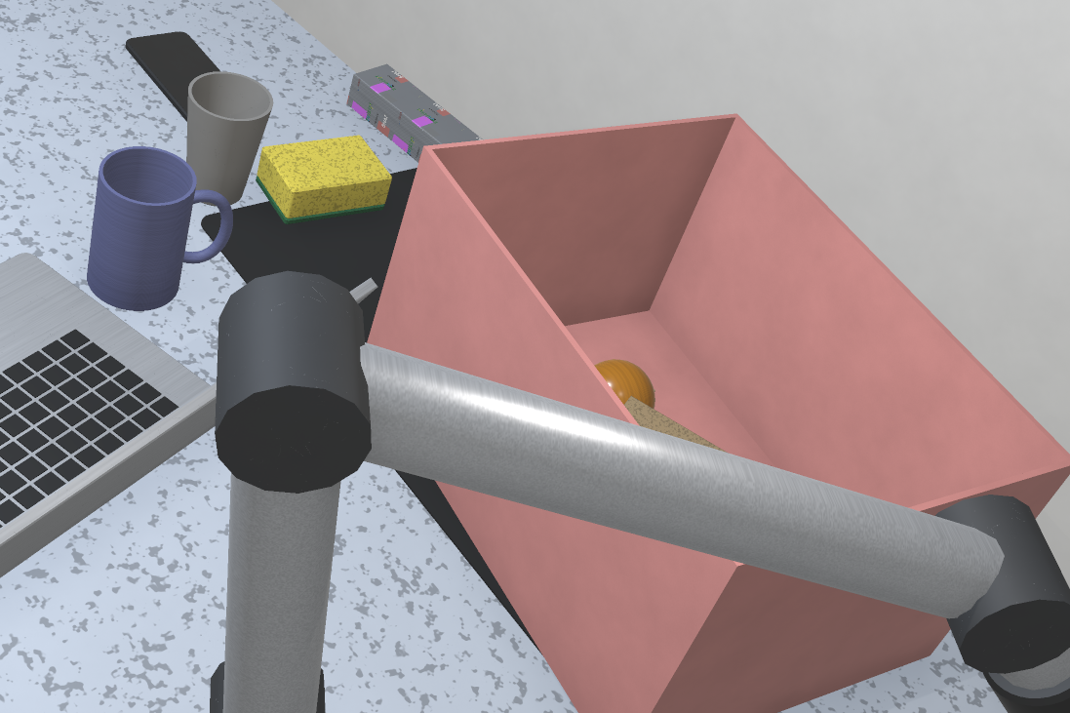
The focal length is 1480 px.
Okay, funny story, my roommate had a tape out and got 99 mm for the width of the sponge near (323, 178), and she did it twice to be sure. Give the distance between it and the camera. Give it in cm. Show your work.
True size: about 9.9 cm (from the question)
Opposite edges: (319, 139), (328, 218)
Size in the image = sqrt((328 - 319)^2 + (218 - 139)^2) = 80 px
Depth = focal length * true size / size in the image = 1480 * 9.9 / 80 = 183.2 cm
